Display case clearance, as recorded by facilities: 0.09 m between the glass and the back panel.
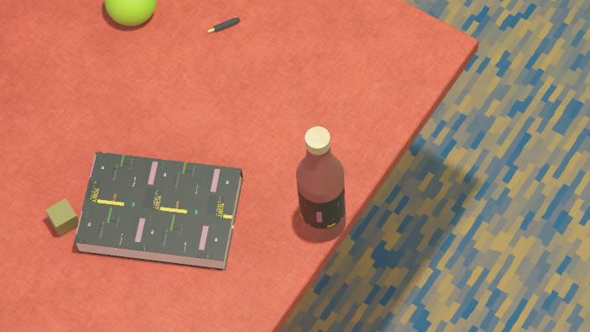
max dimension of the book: 0.2 m
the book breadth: 0.14 m
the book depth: 2.07 m
